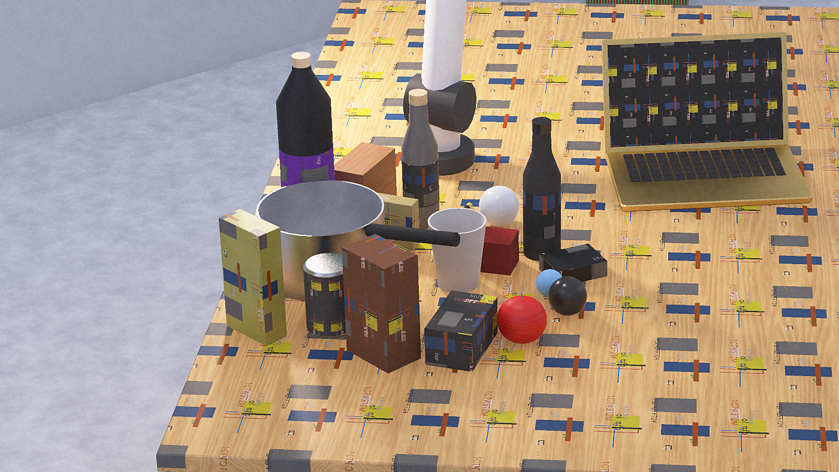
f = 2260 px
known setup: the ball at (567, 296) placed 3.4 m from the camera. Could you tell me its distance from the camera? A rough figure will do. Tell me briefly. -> Depth: 3.4 m.
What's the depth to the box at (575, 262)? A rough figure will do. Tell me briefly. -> It's 3.5 m away.
